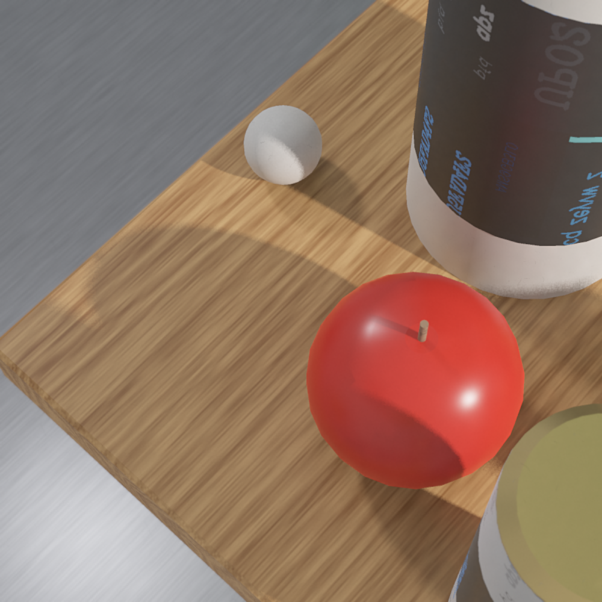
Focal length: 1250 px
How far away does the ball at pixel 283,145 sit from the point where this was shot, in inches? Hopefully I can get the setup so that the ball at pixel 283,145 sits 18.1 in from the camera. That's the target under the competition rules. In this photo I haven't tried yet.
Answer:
17.8 in
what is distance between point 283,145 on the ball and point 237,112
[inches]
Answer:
46.5 in
